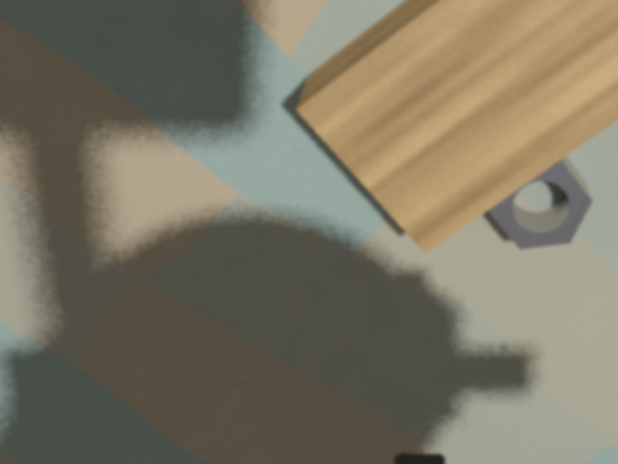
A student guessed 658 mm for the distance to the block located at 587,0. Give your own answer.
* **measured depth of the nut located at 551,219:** 217 mm.
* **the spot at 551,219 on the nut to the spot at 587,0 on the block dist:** 56 mm.
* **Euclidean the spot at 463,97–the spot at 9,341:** 127 mm.
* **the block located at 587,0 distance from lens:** 178 mm.
